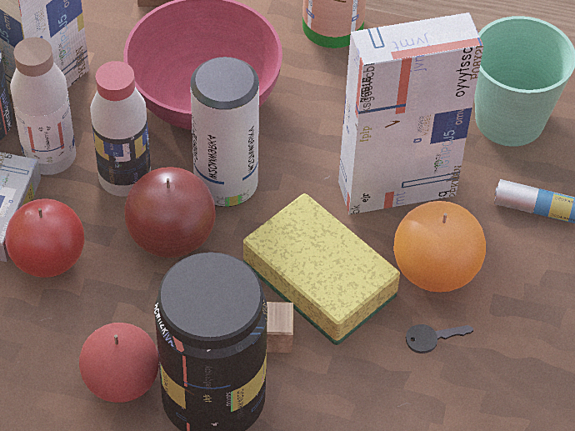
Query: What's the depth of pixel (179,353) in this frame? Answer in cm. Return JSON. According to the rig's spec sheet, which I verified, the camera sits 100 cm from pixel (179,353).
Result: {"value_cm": 100}
